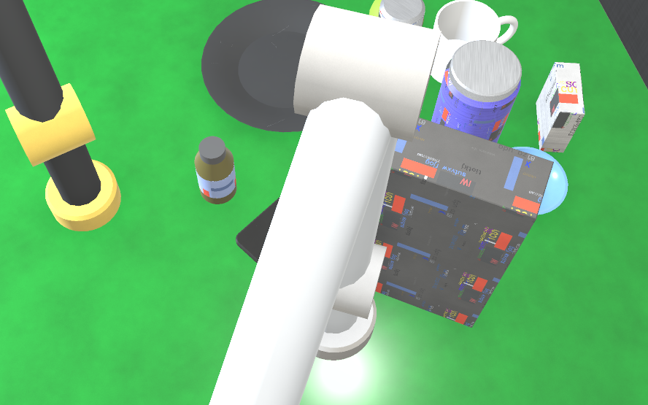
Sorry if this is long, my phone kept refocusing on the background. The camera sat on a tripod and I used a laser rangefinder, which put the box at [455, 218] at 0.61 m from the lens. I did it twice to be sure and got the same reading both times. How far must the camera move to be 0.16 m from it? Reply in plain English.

It works out to 0.45 m.

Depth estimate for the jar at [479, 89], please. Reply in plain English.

Depth: 0.758 m.

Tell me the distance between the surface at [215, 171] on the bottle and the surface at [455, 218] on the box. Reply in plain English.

Straight line: 0.261 m.

